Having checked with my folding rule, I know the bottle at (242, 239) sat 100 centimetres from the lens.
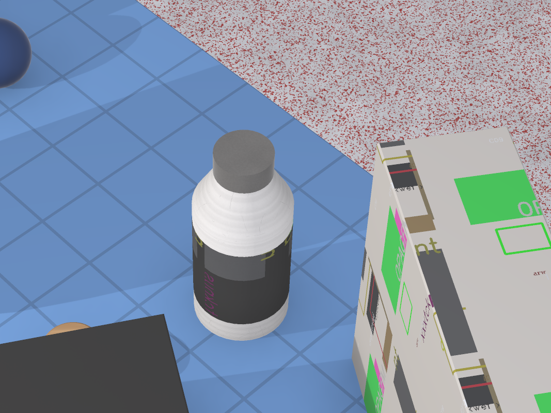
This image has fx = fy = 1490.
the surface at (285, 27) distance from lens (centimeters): 276.6
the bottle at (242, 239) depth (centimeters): 100
